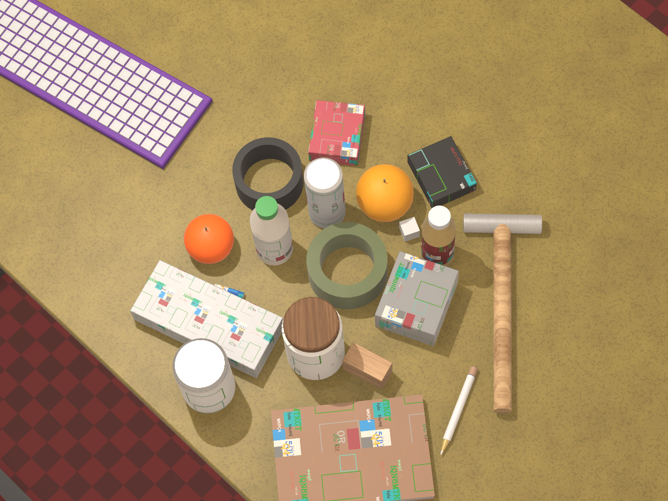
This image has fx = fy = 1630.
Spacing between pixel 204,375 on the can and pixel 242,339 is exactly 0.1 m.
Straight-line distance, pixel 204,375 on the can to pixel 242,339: 0.1 m.
